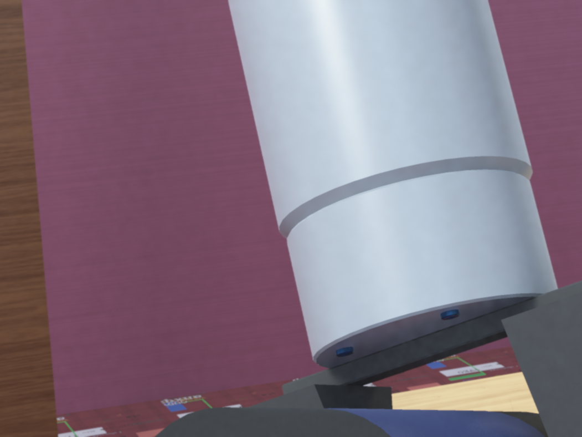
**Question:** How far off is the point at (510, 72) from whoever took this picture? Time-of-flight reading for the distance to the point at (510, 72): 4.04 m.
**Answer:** 4.04 m.

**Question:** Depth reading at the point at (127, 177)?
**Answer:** 3.82 m.

